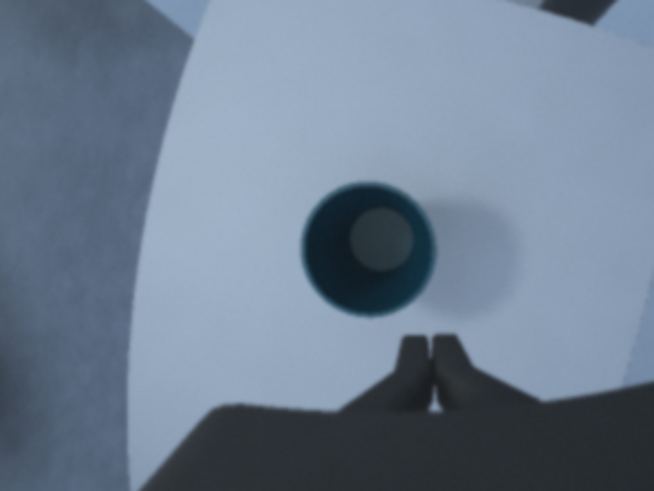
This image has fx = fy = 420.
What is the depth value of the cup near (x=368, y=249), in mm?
It's 376 millimeters away.

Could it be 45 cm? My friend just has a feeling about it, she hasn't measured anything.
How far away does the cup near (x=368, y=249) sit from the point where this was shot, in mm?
It's 376 millimeters away.

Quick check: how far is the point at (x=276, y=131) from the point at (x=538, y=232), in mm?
They're about 263 millimeters apart.

